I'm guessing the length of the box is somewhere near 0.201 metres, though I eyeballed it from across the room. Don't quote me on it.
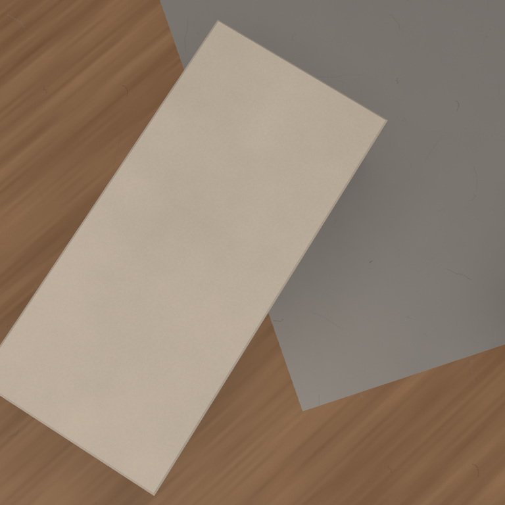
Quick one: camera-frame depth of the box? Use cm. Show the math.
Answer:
Real span ~ 17.6 cm
Opposite edges: (65, 437), (304, 70)
Span in pixels = sqrt((304 - 65)**2 + (437 - 70)**2) = 438 px
Focal length ~ 1100 px
Depth = focal length * real span / span in pixels = 1100 * 17.6 / 438 = 44.2 cm
